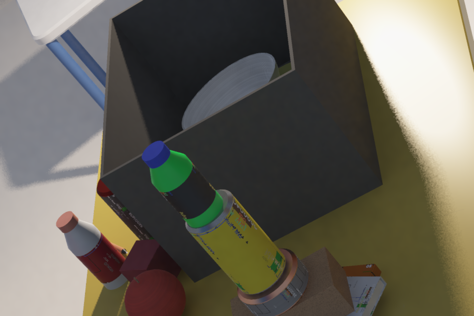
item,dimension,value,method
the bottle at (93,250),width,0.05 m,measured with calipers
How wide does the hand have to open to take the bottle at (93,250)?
That's given as 0.05 m.
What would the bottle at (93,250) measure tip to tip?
0.14 m end to end.
